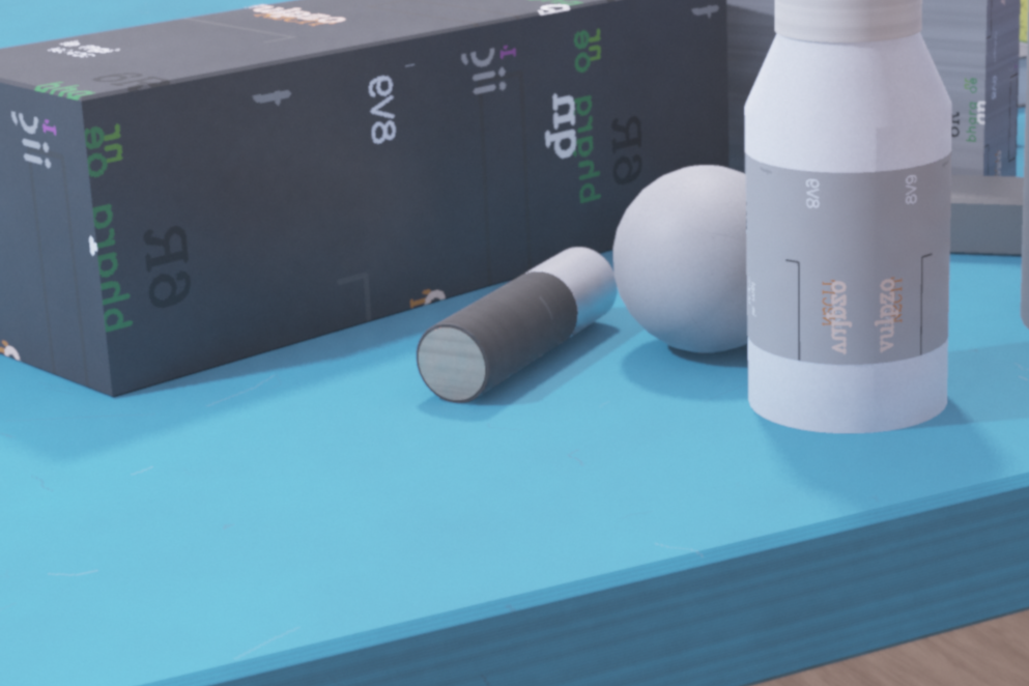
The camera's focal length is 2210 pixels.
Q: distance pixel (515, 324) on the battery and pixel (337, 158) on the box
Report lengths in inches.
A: 2.7 in.
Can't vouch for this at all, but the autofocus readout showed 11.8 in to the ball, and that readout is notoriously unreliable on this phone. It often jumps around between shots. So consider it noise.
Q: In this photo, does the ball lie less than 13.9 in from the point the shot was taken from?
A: No.
